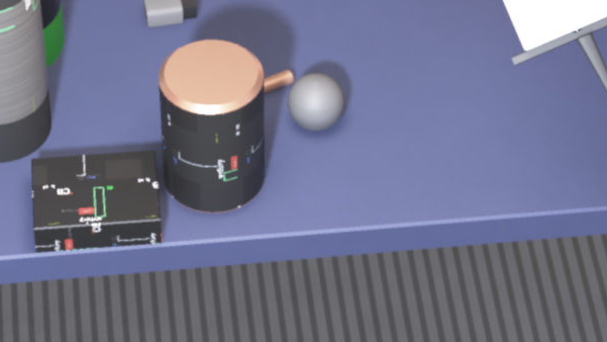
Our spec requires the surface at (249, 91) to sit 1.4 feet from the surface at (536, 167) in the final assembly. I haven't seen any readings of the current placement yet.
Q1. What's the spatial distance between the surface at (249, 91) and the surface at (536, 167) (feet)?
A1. 0.8

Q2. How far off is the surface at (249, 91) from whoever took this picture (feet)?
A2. 5.8

